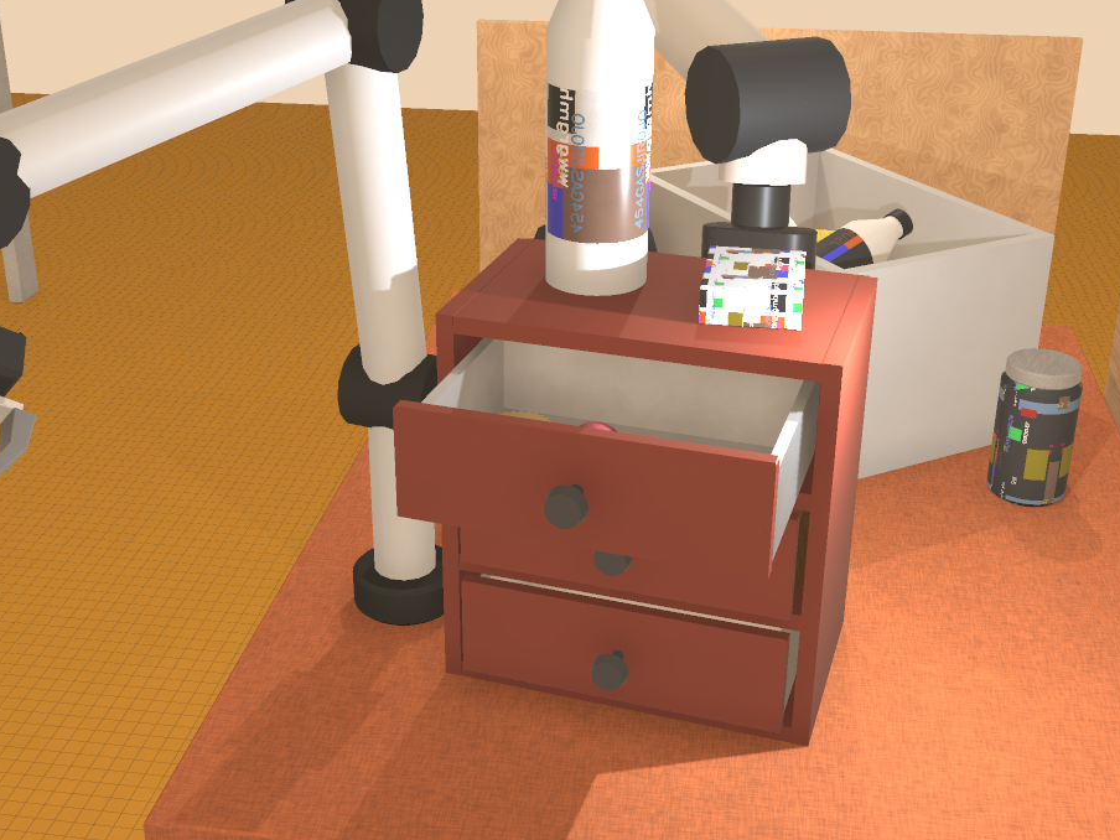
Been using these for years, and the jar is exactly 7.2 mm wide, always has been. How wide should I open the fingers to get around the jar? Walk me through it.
7.2 mm can't be right, so I'll go by the picture.
Depth ~ 141.6 cm
Endpoints: (995, 421), (1074, 434)
Size in the image = sqrt((1074 - 995)**2 + (434 - 421)**2) = 80 px
Focal length ~ 1510 px
Physical size = depth * size in the image / focal length = 141.6 * 80 / 1510 = 7.5 cm
